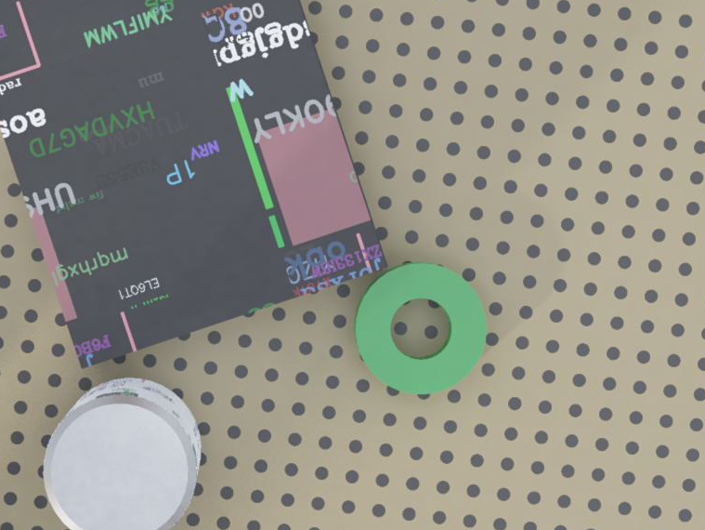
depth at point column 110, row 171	124.4 centimetres
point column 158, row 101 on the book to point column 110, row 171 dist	4.3 centimetres
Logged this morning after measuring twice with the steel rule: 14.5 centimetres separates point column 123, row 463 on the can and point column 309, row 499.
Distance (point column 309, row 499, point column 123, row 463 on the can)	14.5 centimetres
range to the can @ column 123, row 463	115.5 centimetres
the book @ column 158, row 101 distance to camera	122.5 centimetres
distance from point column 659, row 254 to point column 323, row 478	20.9 centimetres
